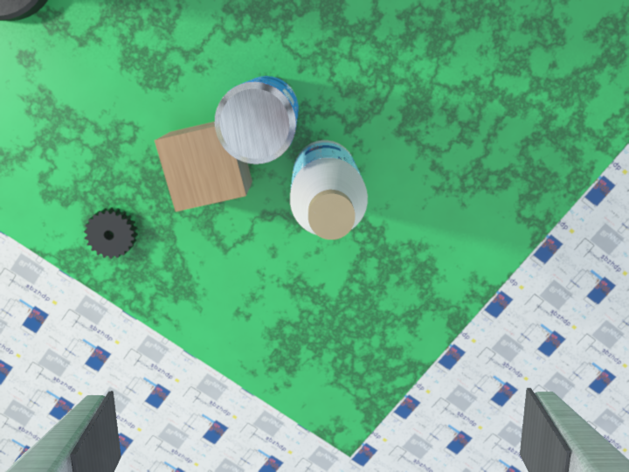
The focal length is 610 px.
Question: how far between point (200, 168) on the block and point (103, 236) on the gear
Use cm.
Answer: 12.6

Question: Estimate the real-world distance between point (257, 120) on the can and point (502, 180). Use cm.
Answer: 25.5

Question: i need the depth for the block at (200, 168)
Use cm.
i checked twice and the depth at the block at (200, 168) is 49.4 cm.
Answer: 49.4

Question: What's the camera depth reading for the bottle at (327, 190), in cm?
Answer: 40.3

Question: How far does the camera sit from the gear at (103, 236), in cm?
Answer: 55.5

